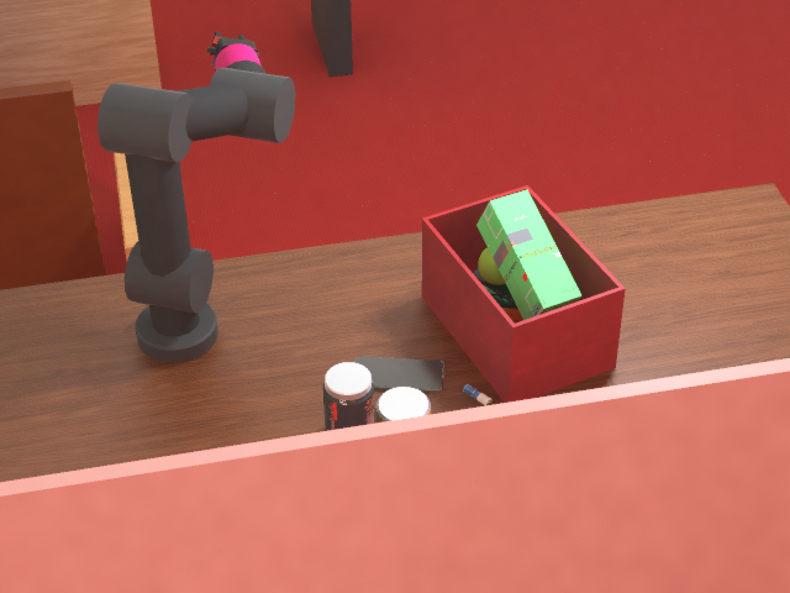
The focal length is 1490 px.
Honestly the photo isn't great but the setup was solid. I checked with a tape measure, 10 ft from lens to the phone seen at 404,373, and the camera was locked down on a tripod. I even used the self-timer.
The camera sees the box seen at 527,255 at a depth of 10 ft.
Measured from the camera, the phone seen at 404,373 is 10 ft away.
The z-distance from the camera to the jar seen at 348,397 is 9 ft.
